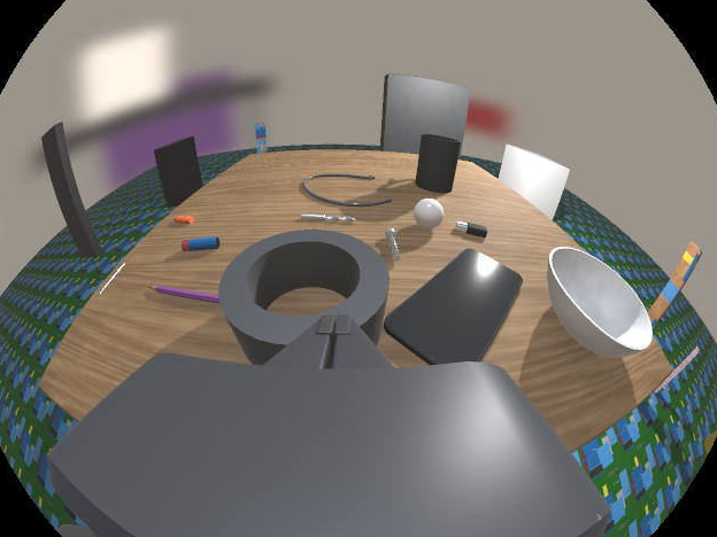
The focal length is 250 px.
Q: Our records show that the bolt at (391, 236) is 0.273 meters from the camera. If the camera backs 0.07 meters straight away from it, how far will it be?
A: That comes to 0.343 meters.
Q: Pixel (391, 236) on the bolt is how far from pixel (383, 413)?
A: Measured point to point, pixel (391, 236) on the bolt and pixel (383, 413) are 0.252 meters apart.
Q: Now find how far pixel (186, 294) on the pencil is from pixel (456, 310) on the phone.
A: Taking depth into account, pixel (456, 310) on the phone and pixel (186, 294) on the pencil are 0.24 meters apart.
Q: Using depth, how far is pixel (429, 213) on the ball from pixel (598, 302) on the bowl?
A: Straight-line distance, pixel (429, 213) on the ball to pixel (598, 302) on the bowl: 0.243 meters.
